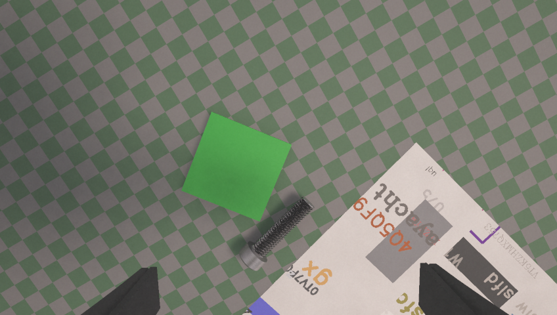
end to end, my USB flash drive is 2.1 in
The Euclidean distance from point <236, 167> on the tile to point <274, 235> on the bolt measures 1.7 in.
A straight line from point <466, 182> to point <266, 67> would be 5.3 in long.
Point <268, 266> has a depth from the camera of 7.7 in.
